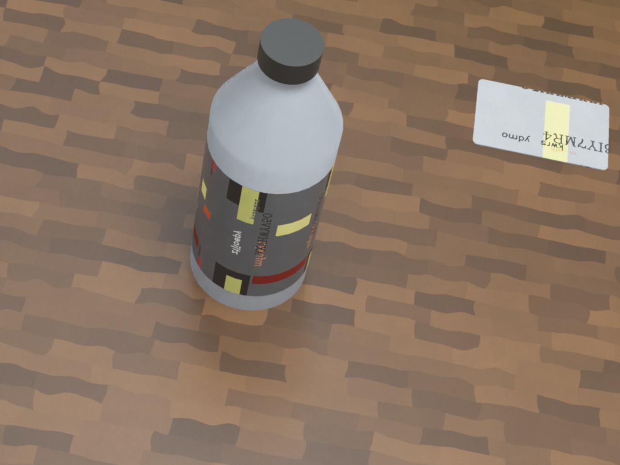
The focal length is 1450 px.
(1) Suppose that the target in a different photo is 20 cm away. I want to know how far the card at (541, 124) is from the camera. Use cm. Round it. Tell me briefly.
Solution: About 92 cm.
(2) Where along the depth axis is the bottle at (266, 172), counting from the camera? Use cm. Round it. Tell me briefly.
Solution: Roughly 70 cm from the viewpoint.
